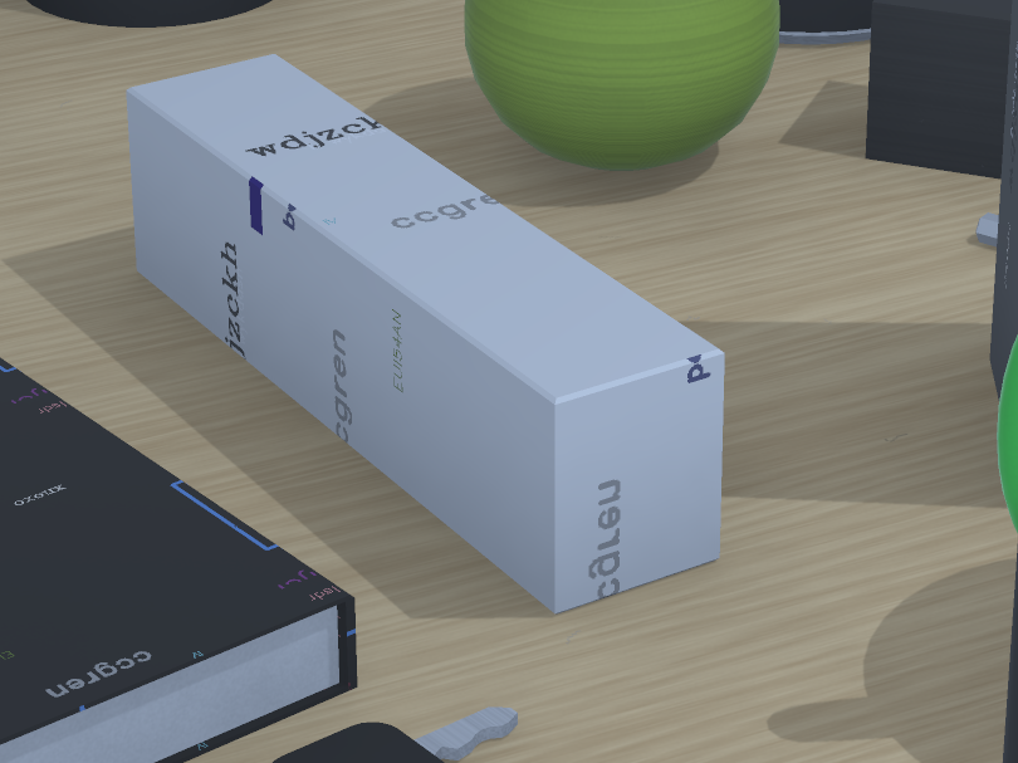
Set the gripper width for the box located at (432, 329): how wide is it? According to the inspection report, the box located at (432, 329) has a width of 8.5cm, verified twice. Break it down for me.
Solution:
True span = 8.5 cm, as given
So the width is 8.5 cm.
